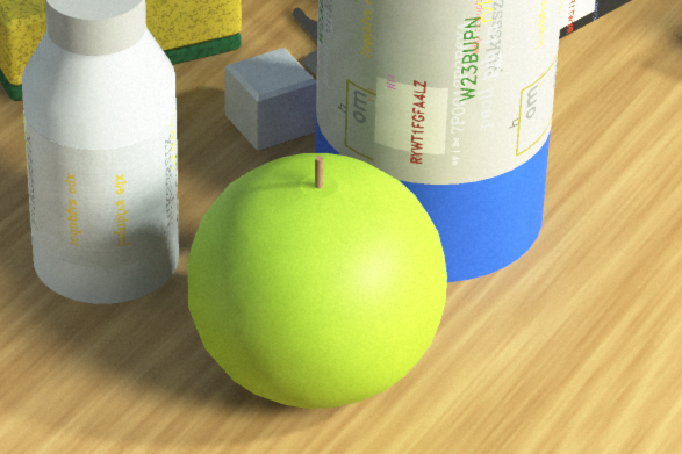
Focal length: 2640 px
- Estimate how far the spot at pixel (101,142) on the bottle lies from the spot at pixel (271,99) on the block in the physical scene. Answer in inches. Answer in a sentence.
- Taking depth into account, the spot at pixel (271,99) on the block and the spot at pixel (101,142) on the bottle are 4.2 inches apart.
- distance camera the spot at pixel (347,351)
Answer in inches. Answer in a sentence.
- Measured from the camera, the spot at pixel (347,351) is 29.9 inches away.
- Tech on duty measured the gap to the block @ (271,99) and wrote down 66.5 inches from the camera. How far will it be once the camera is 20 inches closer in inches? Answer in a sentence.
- That would be 46.5 inches.
